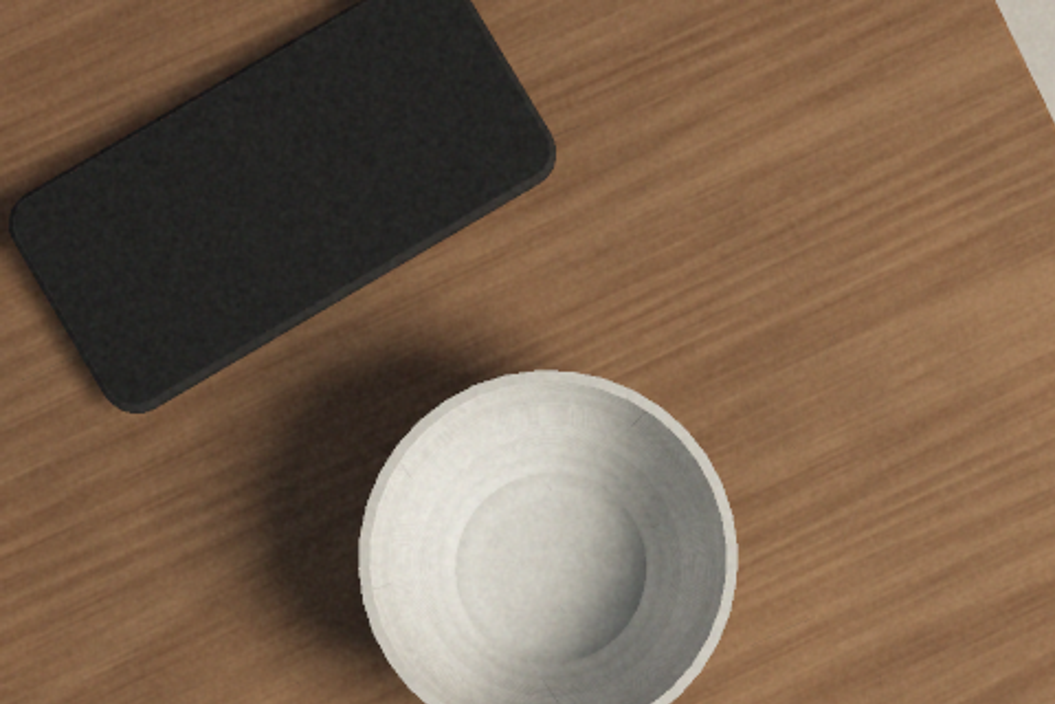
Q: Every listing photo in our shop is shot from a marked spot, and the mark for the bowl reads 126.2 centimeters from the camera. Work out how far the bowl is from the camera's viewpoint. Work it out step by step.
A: Depth = 126.2 cm, as given
No estimate is needed, so the answer is 126.2 cm.
